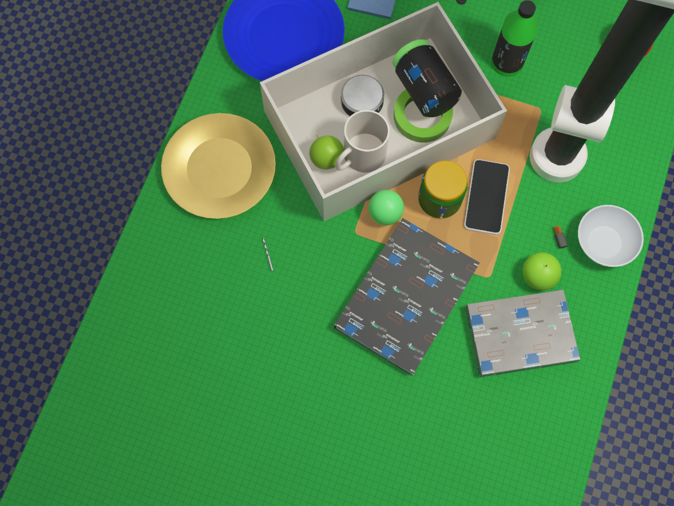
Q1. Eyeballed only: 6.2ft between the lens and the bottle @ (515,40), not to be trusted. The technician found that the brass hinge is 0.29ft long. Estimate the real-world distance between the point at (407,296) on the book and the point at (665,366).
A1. 3.8ft

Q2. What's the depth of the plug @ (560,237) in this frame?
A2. 5.5ft

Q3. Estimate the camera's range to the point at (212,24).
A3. 9.2ft

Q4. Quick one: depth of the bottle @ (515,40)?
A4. 5.5ft

